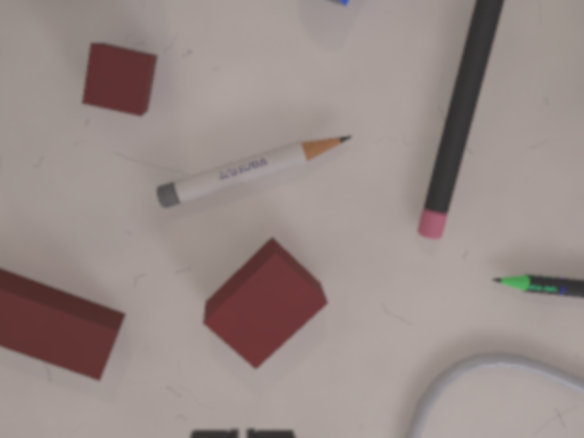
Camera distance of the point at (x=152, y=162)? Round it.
28 cm
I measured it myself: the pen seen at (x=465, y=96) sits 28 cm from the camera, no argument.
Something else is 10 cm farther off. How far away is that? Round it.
38 cm
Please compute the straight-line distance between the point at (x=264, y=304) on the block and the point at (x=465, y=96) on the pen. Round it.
12 cm
